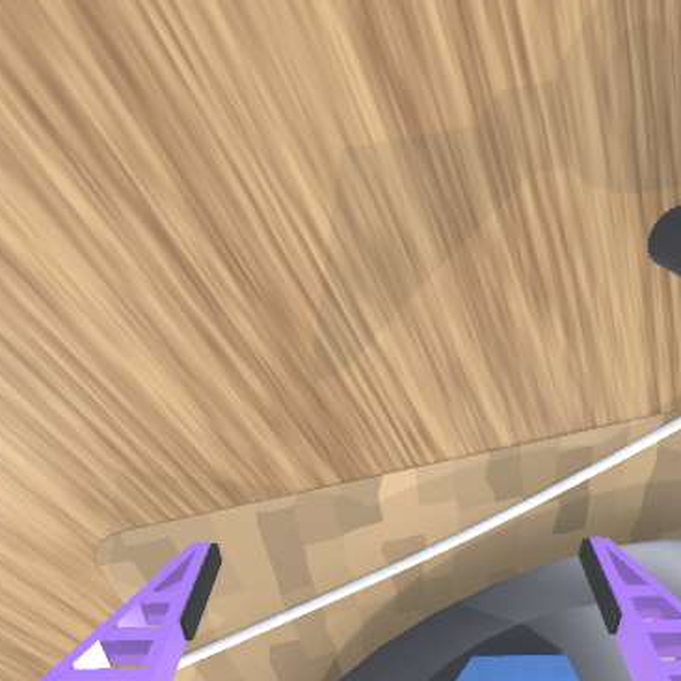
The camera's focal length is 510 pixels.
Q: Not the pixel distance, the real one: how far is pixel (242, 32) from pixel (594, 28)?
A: I'd say 7.4 centimeters.
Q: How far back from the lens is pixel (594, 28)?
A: Depth: 10.9 centimeters.
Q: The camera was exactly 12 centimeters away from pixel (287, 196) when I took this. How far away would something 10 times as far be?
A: Going by the figure you gave, it's 120 centimeters.
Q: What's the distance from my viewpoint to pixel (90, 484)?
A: Depth: 15.1 centimeters.
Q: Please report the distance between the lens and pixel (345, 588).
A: 18.4 centimeters from the camera.
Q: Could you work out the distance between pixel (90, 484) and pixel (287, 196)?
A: Straight line: 9.8 centimeters.
